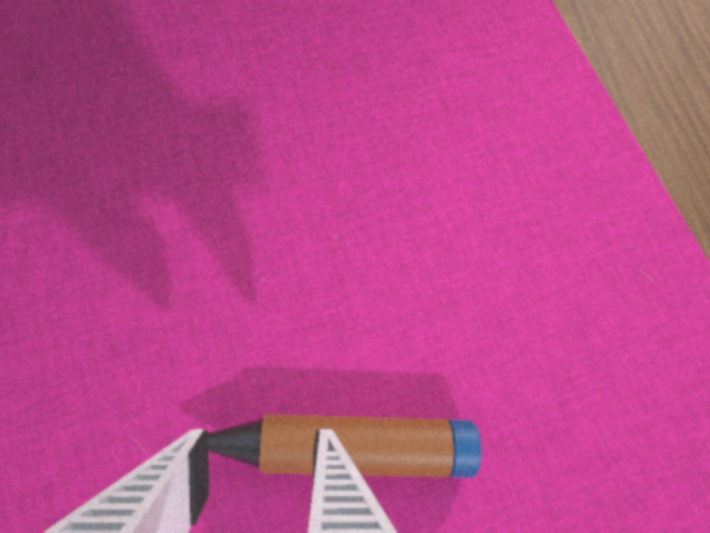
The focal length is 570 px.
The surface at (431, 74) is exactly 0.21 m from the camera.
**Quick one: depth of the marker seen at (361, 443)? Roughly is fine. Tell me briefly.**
Depth: 0.15 m.

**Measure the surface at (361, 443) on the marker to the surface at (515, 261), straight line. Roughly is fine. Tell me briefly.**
It comes to 0.08 m.

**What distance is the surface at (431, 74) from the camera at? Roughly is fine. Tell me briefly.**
The camera is 0.21 m from the surface at (431, 74).

